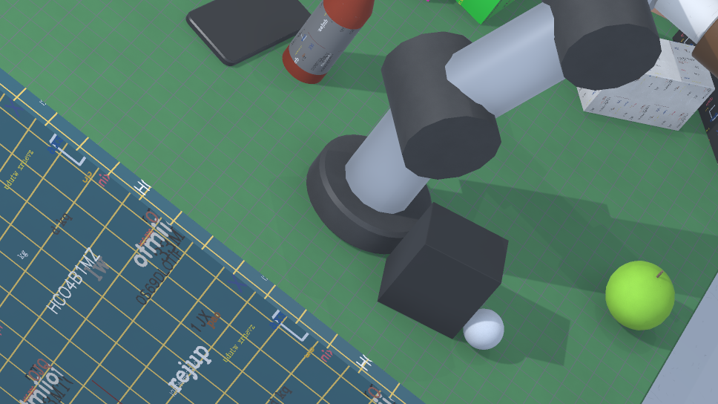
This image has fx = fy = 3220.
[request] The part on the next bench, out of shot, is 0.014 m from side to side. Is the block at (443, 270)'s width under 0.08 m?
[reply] Nope.
